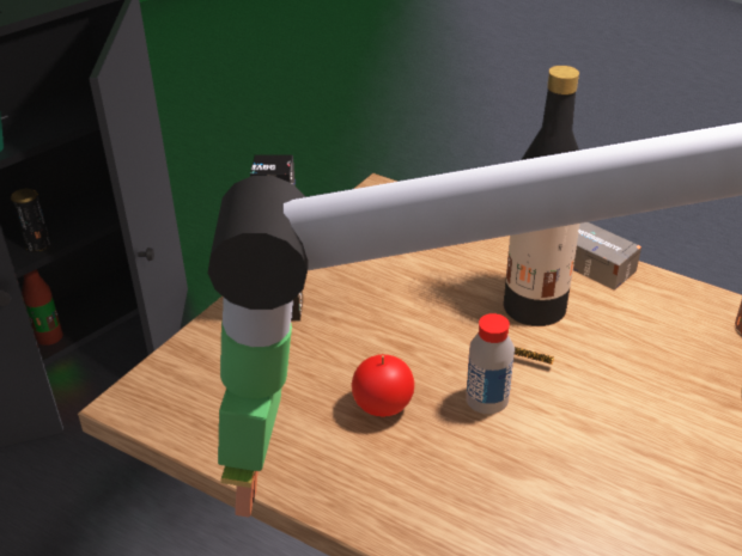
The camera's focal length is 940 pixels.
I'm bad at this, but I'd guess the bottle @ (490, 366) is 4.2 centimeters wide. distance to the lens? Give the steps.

Real size ≈ 4.4 cm
Endpoints: (468, 361), (512, 365)
Size in pixels = √((512 - 468)² + (365 - 361)²) = 44 px
Depth = focal length · real size / size in pixels = 940 · 4.4 / 44 = 94.0 cm
